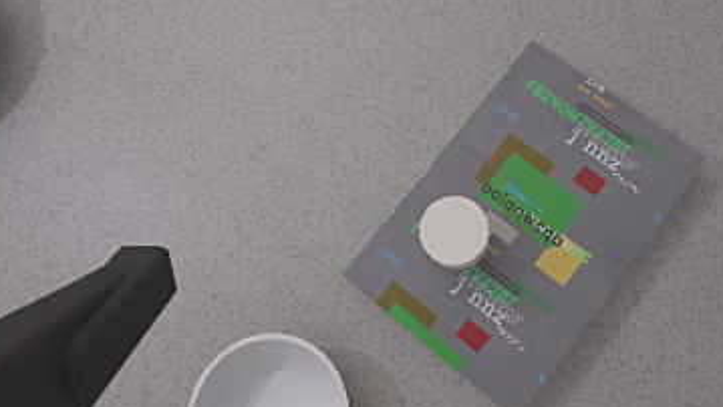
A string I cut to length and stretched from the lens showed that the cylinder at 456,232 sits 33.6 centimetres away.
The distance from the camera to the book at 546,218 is 35.5 centimetres.
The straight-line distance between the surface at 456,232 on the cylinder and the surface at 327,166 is 11.6 centimetres.
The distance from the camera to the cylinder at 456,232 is 33.6 centimetres.
